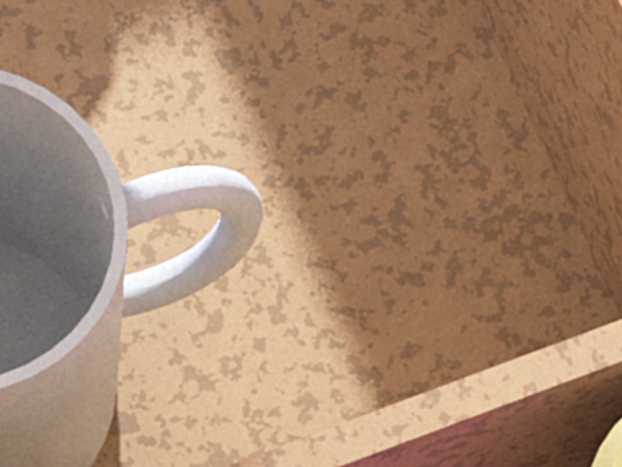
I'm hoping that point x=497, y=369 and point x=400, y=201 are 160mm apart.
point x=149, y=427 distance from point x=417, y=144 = 102mm
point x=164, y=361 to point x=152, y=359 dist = 3mm
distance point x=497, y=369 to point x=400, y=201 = 145mm
